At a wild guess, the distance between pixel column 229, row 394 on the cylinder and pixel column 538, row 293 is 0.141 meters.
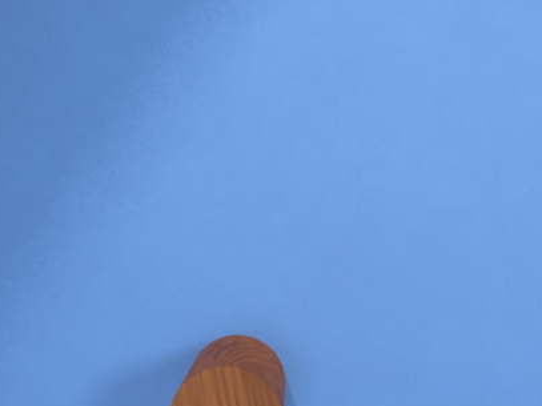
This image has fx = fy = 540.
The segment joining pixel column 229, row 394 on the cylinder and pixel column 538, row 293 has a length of 0.142 meters.
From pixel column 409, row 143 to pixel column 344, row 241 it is 0.053 meters.
